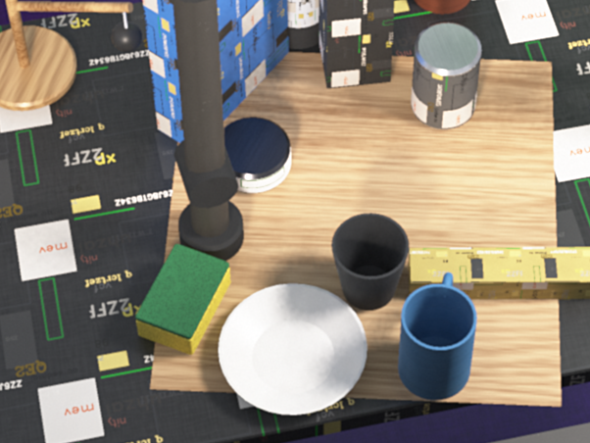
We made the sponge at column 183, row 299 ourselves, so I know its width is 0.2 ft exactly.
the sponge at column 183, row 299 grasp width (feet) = 0.2
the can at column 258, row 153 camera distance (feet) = 6
